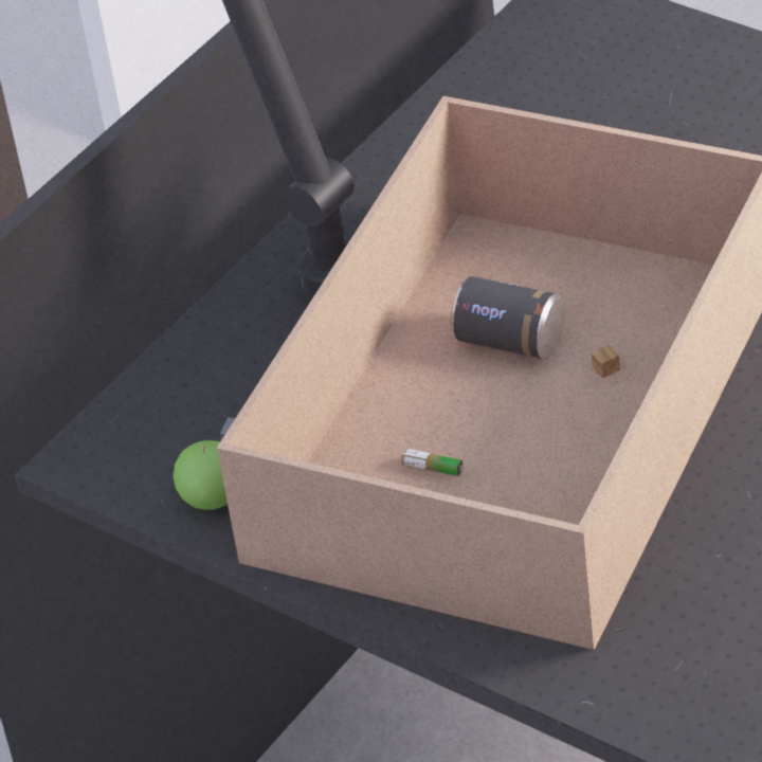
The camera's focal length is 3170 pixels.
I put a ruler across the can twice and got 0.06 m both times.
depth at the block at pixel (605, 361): 2.84 m
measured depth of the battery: 2.77 m
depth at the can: 2.84 m
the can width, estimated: 0.06 m
